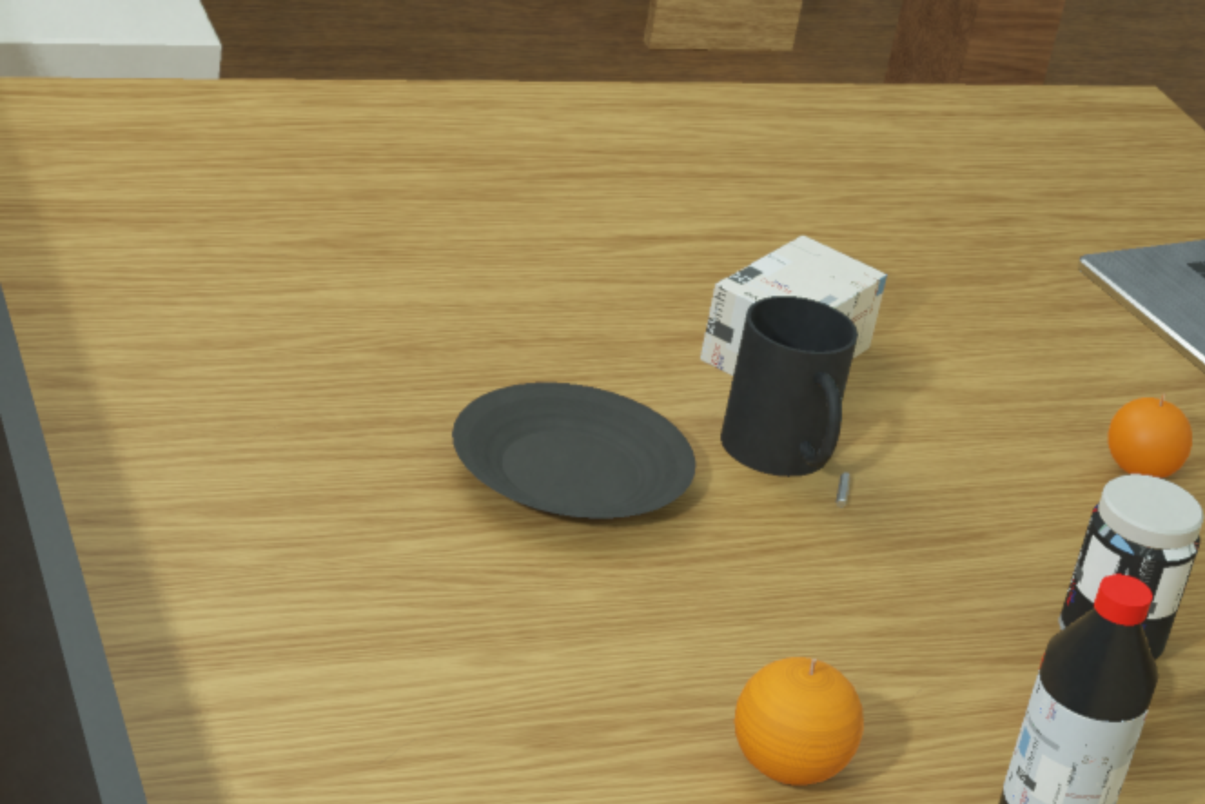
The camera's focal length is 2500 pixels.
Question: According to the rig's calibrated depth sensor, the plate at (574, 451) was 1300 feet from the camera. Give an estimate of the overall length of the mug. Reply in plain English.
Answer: 0.4 feet, roughly.

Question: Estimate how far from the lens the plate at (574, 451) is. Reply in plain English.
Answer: It looks closer to 5.6 feet, so I'd double-check that 1300 feet.

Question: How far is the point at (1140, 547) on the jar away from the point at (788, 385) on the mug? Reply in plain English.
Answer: ~0.9 feet

